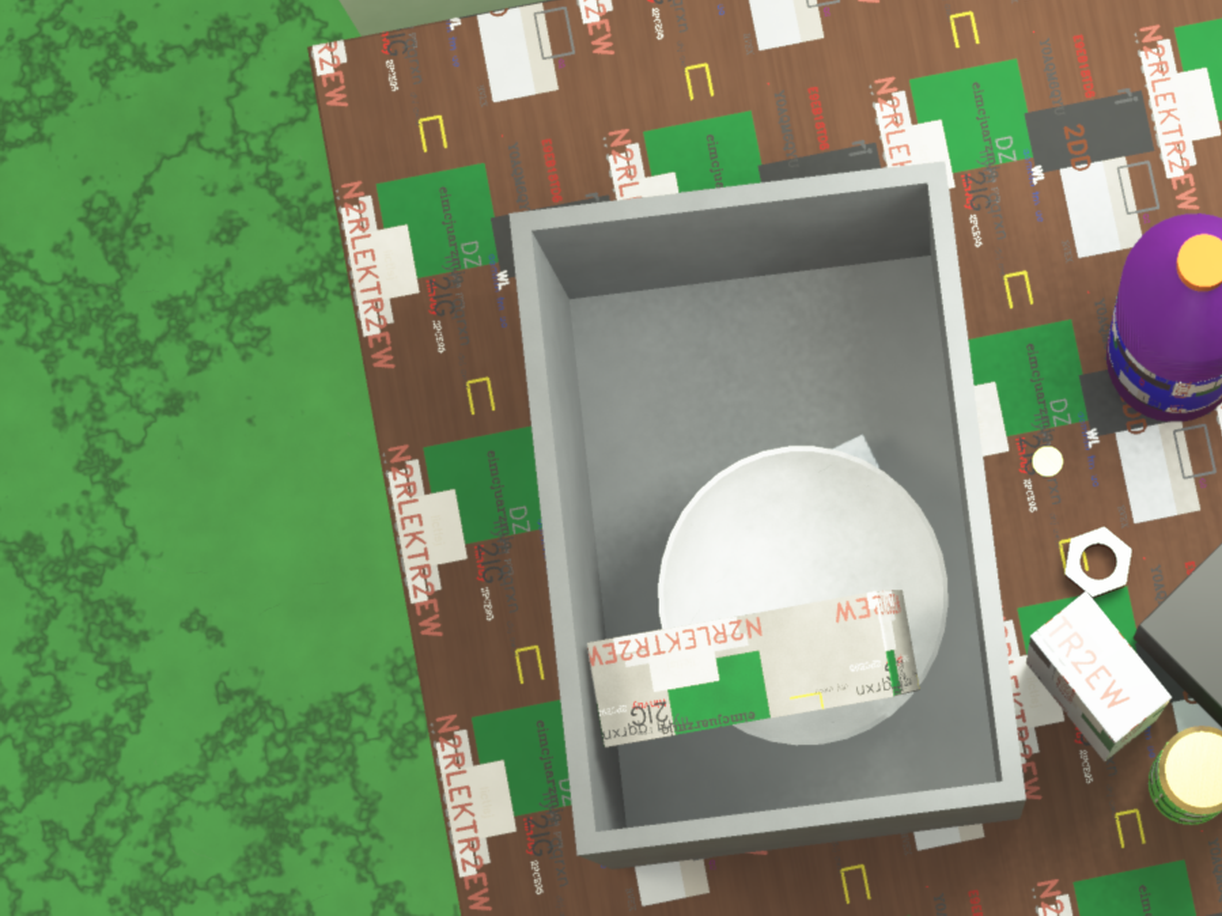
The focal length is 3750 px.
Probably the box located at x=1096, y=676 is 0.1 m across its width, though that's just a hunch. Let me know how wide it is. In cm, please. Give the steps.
Distance from the camera ≈ 221.4 cm
Edges: (1051, 621), (1139, 731)
Size in the image = sqrt((1139 - 1051)^2 + (731 - 621)^2) = 141 px
Actual size = distance from the camera * size in the image / focal length = 221.4 * 141 / 3750 = 8.3 cm
